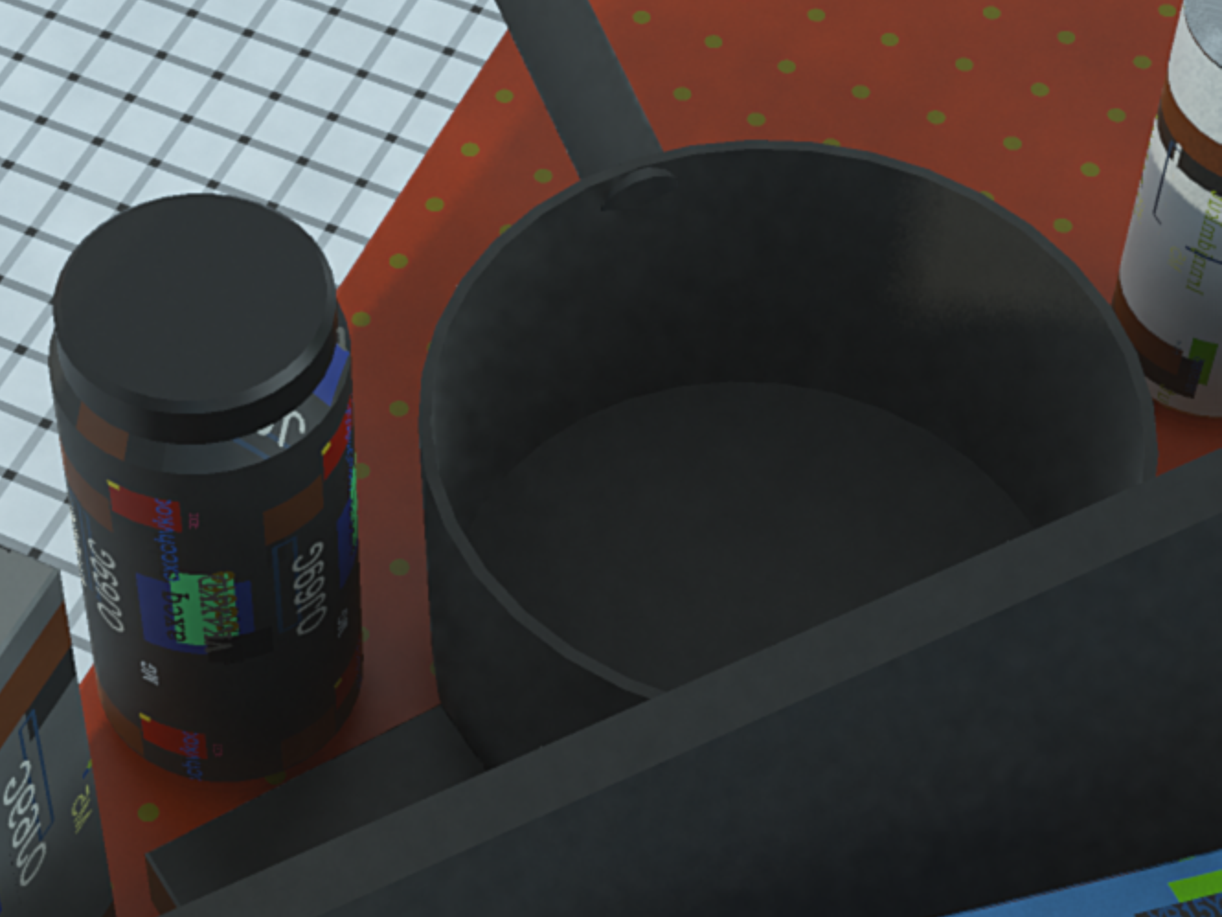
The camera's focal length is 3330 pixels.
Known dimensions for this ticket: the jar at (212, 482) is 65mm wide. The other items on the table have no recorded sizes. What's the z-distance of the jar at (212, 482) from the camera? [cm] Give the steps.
Real span ≈ 6.5 cm, as given
Edge pixels: (68, 495), (355, 479)
Span in the image = √((355 - 68)² + (495 - 479)²) = 287 px
Distance = focal length · real span / span in the image = 3330 · 6.5 / 287 = 75.4 cm
